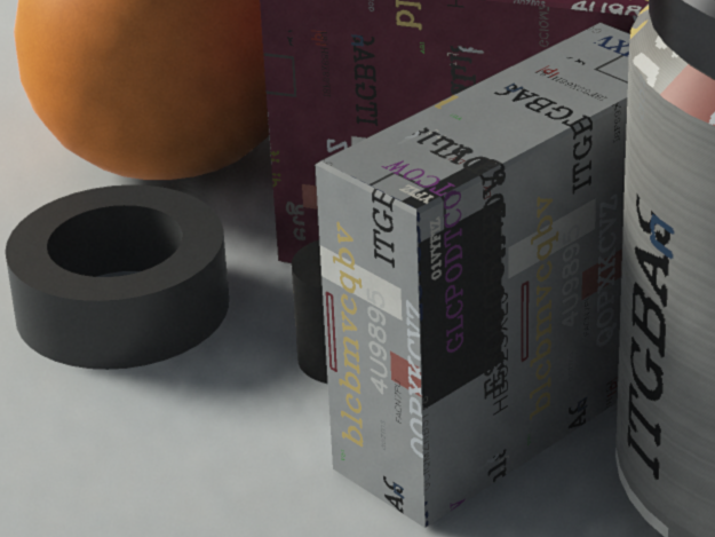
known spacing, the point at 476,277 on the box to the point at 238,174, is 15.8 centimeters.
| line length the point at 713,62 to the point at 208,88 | 18.4 centimeters. |
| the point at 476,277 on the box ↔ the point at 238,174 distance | 15.8 centimeters. |
